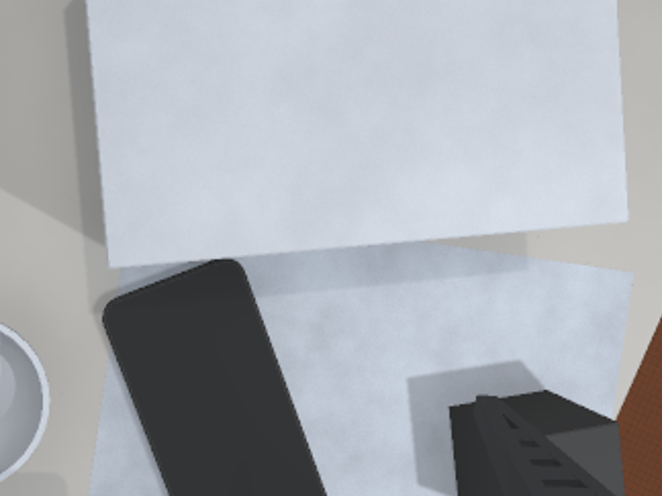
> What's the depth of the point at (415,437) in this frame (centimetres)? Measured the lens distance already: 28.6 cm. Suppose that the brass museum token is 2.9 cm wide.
Seen from the camera, the point at (415,437) lies at a depth of 28.6 cm.
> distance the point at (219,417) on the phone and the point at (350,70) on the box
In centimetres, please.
Going straight from the point at (219,417) on the phone to the point at (350,70) on the box covers 13.6 cm.
